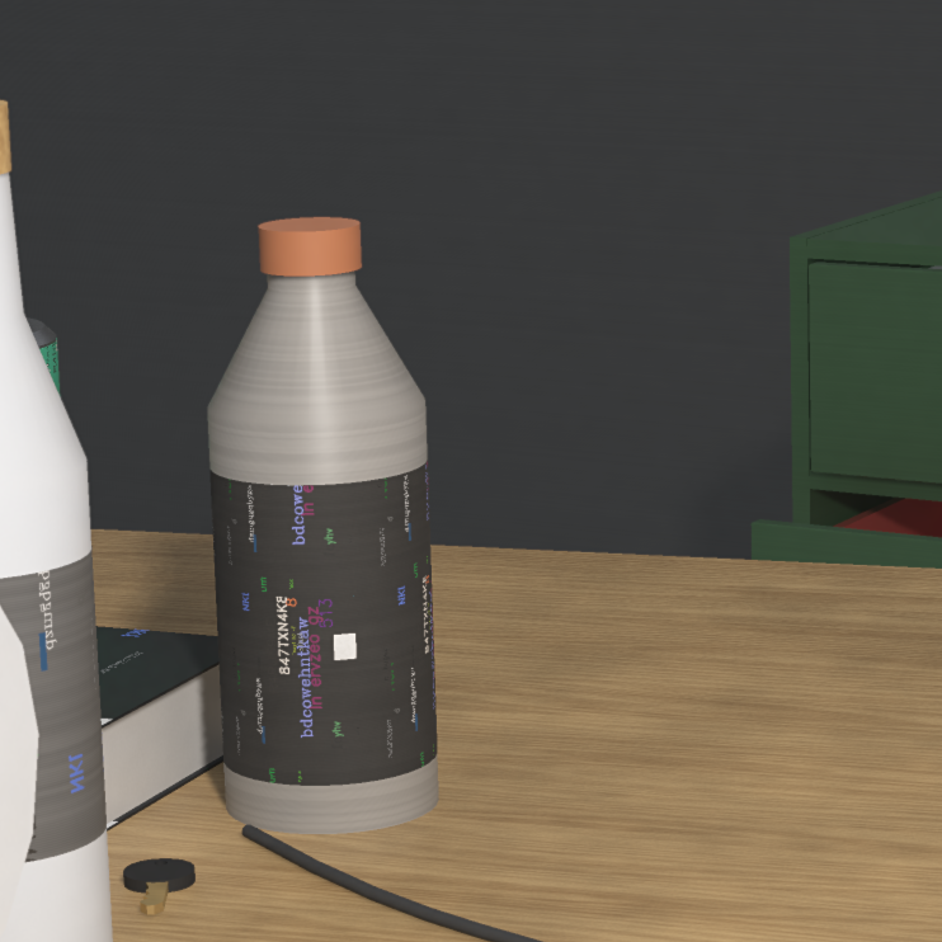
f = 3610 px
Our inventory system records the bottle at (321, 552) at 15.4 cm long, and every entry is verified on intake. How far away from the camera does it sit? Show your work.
Physical span = 15.4 cm (as stated)
Edge pixels: (308, 217), (334, 834)
Apparent span = √((334 - 308)² + (834 - 217)²) = 618 px
Depth = focal length · physical span / apparent span = 3610 · 15.4 / 618 = 90.0 cm
